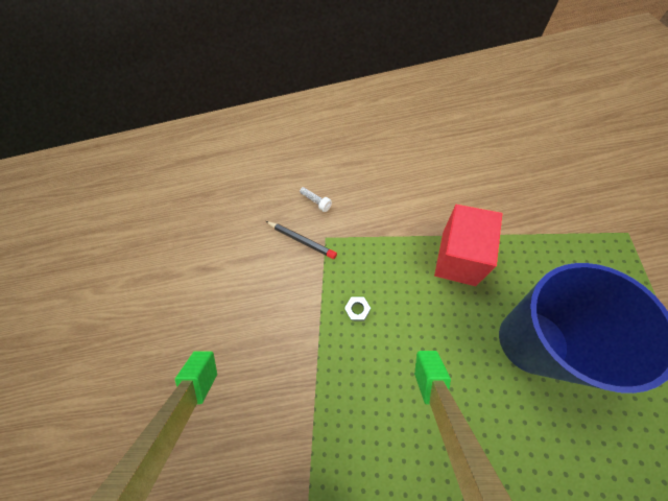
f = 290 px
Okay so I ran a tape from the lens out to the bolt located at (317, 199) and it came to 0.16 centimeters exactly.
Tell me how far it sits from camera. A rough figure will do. 0.16 centimeters can't be right. It looks like about 31 centimeters.
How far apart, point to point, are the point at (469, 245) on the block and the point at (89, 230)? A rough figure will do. 42 centimeters
